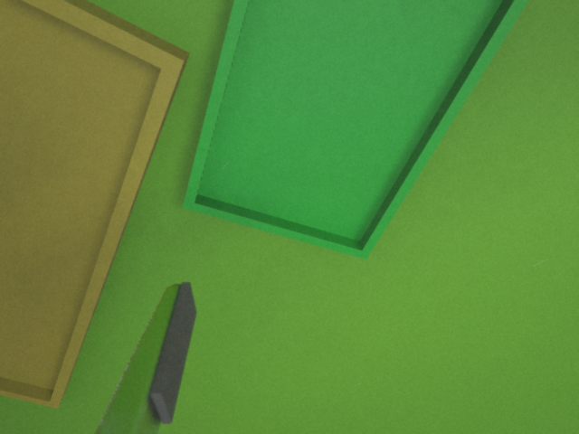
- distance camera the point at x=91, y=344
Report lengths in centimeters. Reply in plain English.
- Maybe 30.8 cm.
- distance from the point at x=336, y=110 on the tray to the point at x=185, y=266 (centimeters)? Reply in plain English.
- My estimate is 13.7 cm.
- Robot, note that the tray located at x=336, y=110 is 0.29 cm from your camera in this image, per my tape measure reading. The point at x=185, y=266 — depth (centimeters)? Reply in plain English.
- About 26.1 cm from the camera.
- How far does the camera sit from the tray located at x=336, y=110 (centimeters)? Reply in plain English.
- That 0.29 cm doesn't fit this picture. I'd estimate 19.8 cm.
